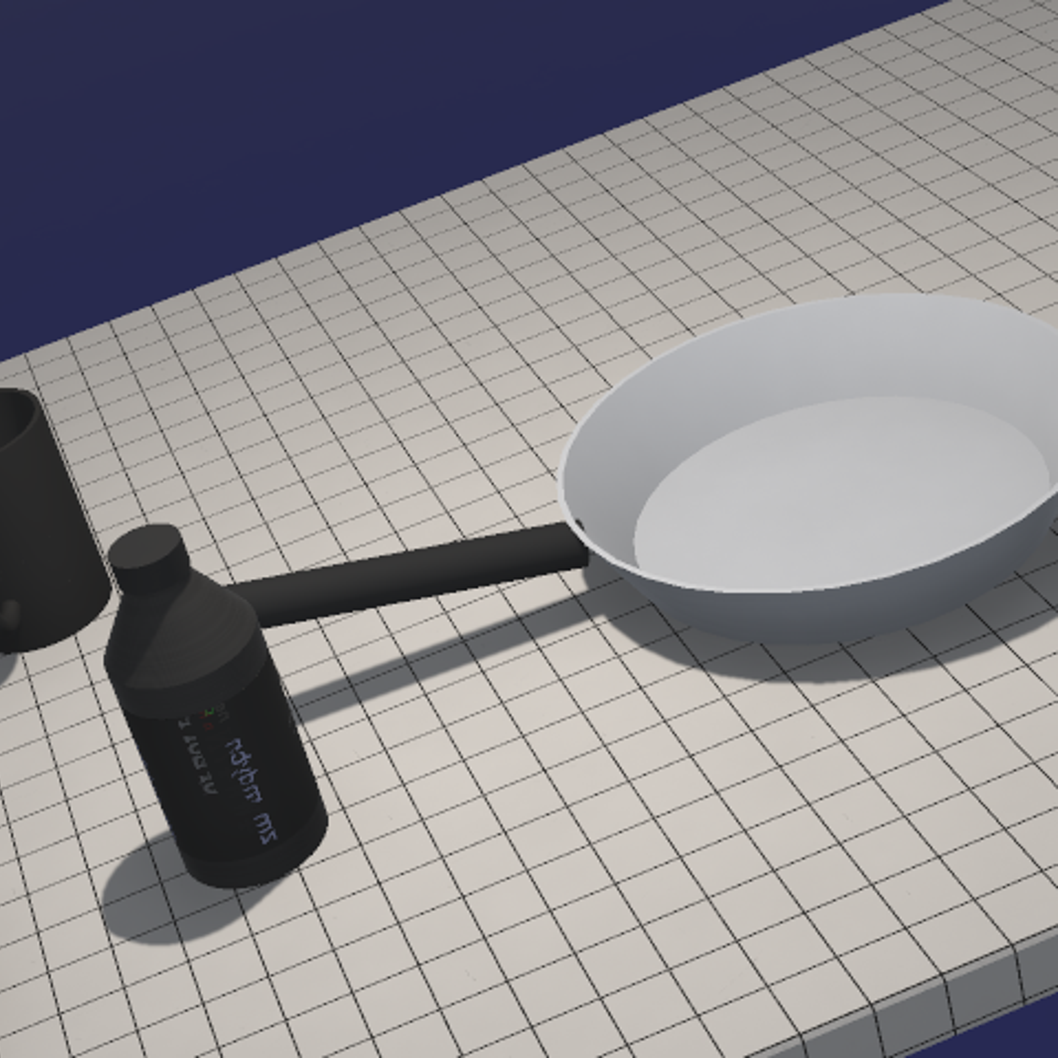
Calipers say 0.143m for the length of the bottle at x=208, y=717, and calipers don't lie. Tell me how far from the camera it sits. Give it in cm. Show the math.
Real span ≈ 14.3 cm, as given
Opposite edges: (136, 530), (275, 878)
Span in pixels = √((275 - 136)² + (878 - 530)²) = 375 px
Focal length ≈ 2450 px
Depth = focal length · real span / span in pixels = 2450 · 14.3 / 375 = 93.4 cm
